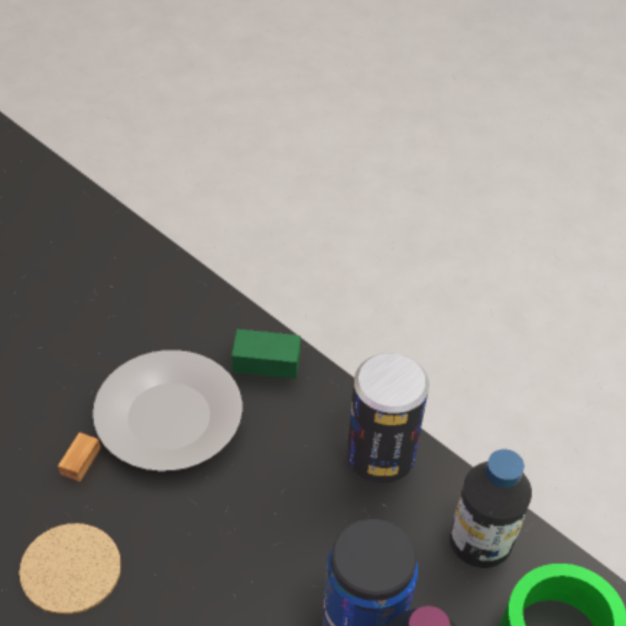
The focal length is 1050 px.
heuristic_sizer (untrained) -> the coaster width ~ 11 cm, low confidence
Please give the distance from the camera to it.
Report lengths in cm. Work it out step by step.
Actual size ≈ 8.8 cm
Endpoints: (20, 568), (119, 568)
Size in the image = 119 - 20 = 99 px
Depth = focal length * actual size / size in the image = 1050 * 8.8 / 99 = 93.3 cm
